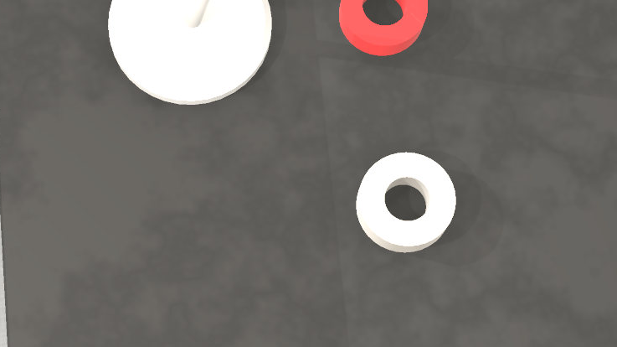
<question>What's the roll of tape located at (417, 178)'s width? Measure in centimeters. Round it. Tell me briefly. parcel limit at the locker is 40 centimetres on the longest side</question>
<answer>7 centimetres, roughly.</answer>
